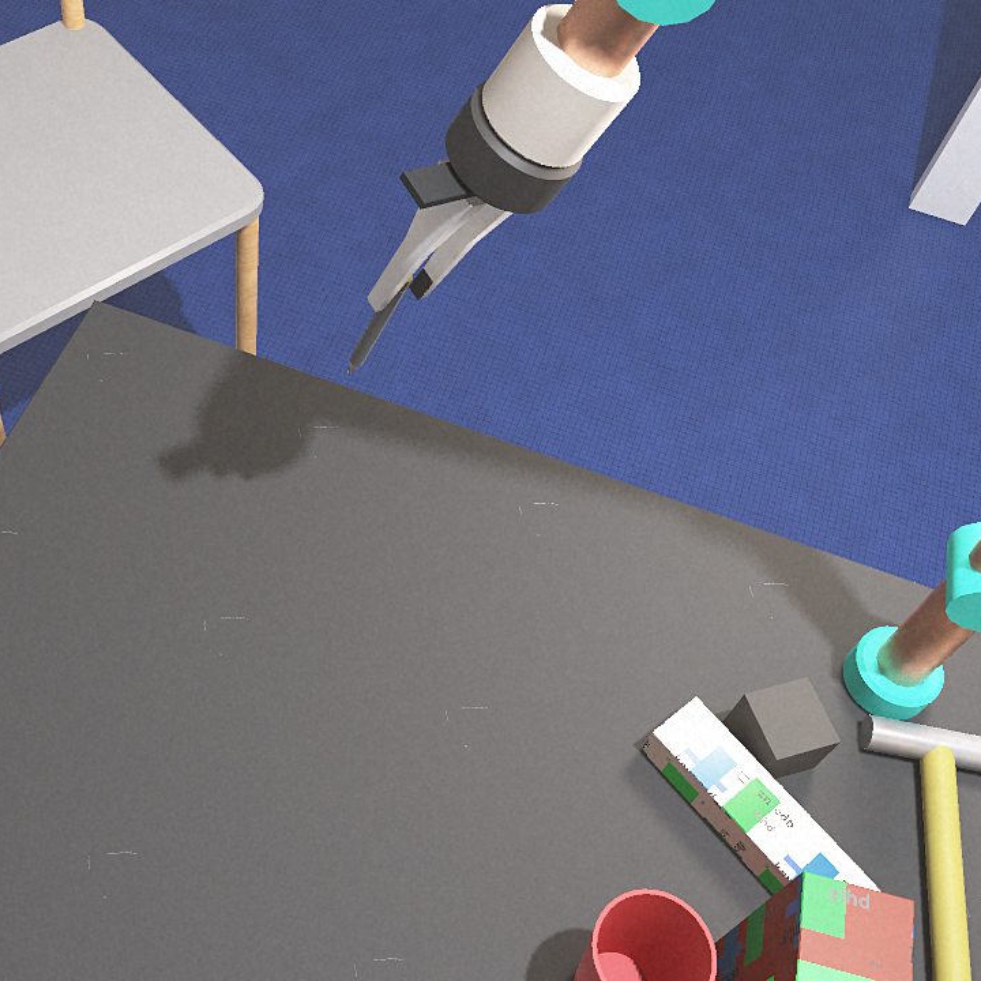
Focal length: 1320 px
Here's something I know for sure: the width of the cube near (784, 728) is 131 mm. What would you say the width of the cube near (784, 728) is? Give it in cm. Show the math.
Physical size ≈ 13.1 cm (as stated)
Answer: 13.1 cm
